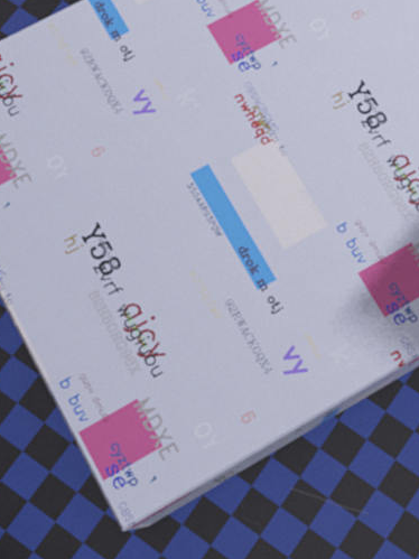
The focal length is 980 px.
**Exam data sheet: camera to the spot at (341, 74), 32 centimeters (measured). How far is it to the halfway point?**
16 centimeters

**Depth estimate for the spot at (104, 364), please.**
~30.4 centimeters

